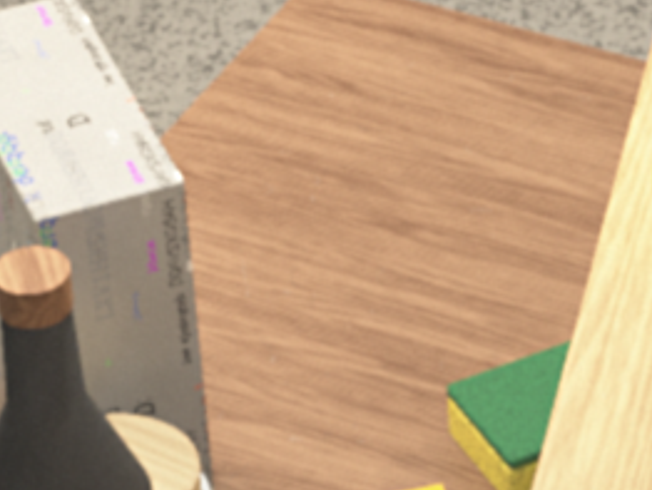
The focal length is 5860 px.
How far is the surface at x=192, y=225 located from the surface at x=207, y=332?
8 centimetres
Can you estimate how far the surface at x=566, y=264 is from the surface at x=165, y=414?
30 centimetres
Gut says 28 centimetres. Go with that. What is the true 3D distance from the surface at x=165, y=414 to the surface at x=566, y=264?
30 centimetres
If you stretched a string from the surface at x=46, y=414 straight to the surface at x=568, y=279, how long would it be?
50 centimetres
